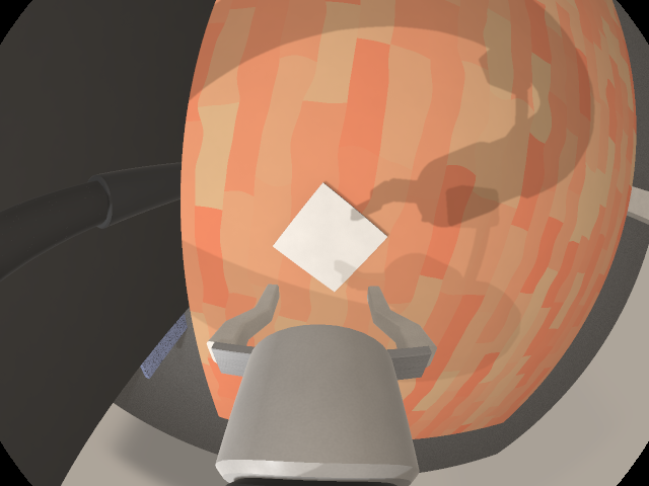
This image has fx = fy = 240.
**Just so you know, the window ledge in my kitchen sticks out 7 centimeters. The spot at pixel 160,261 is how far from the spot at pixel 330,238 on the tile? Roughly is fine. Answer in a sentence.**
In the real scene, the spot at pixel 330,238 on the tile and the spot at pixel 160,261 are separated by 65 centimeters, point to point.

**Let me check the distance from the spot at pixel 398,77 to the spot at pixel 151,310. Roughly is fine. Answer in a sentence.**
As the crow flies, the spot at pixel 398,77 to the spot at pixel 151,310 is 84 centimeters.

